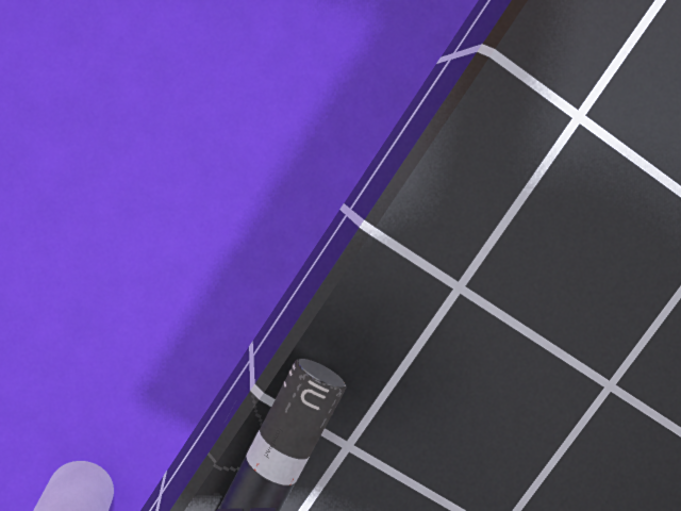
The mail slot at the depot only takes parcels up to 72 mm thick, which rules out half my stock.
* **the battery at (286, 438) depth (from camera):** 119 mm
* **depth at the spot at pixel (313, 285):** 132 mm
